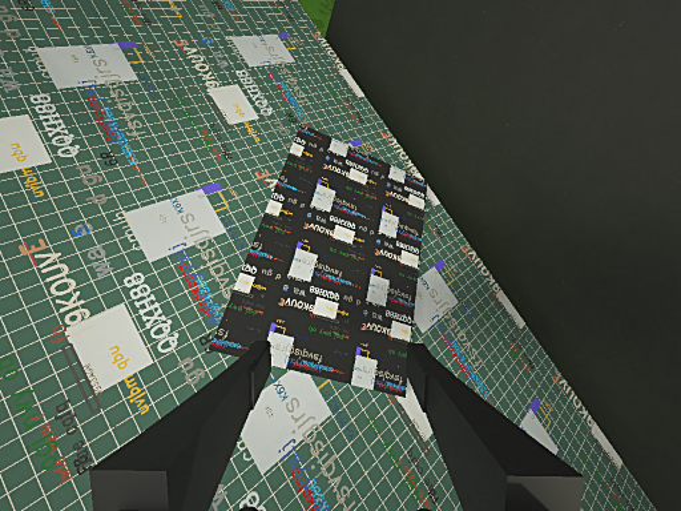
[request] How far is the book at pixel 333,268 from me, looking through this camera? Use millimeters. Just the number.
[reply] 248
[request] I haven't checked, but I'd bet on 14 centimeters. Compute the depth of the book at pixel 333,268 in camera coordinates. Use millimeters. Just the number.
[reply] 248
